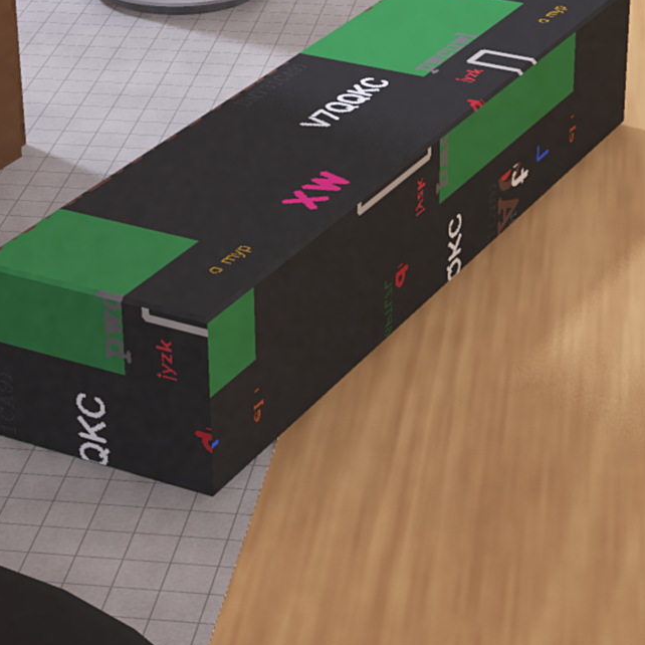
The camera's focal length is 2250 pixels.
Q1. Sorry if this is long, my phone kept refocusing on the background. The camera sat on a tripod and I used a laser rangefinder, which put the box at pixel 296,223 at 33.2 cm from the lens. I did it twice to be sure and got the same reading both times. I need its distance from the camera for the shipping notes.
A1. 33.2 cm

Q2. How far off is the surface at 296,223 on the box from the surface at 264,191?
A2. 1.3 cm

